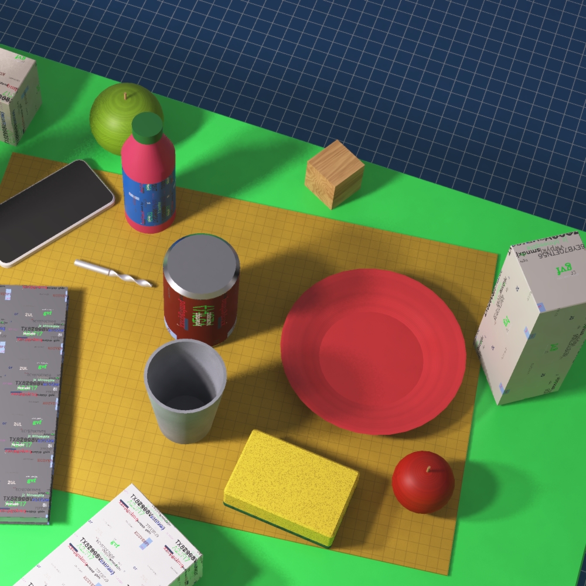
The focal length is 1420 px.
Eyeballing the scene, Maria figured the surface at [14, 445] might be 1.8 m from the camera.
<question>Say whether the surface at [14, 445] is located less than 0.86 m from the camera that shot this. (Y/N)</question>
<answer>N</answer>
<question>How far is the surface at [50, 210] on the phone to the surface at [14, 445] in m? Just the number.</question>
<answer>0.27</answer>
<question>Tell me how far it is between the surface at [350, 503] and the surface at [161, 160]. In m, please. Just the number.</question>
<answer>0.38</answer>
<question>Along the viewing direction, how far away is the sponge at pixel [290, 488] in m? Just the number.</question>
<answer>1.33</answer>
